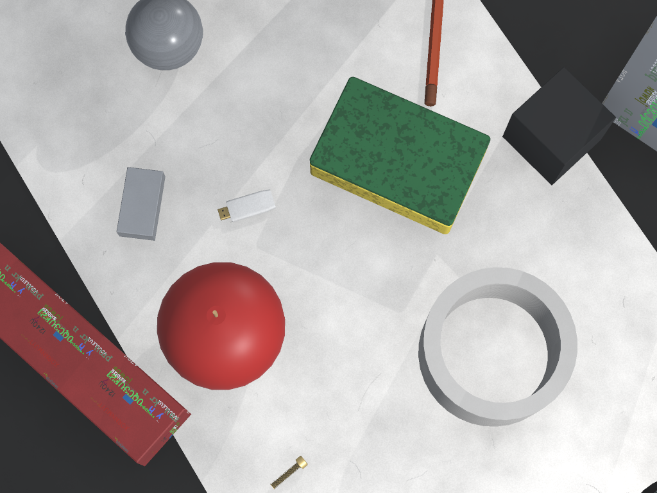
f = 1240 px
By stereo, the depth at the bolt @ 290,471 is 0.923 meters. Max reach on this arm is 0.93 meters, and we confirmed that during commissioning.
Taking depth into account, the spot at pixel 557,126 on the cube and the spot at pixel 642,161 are 0.097 meters apart.
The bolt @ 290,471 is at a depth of 0.923 meters.
